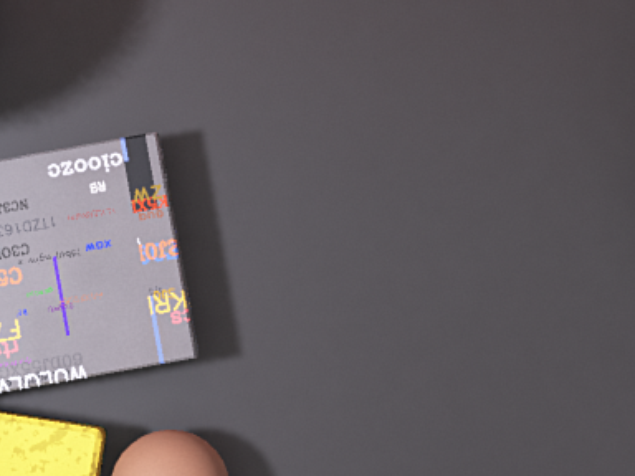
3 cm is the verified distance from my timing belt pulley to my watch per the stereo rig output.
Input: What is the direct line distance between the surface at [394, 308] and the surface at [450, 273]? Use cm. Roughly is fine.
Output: 2
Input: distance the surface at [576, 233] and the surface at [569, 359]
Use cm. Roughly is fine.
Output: 4
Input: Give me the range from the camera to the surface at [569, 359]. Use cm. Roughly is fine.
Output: 100
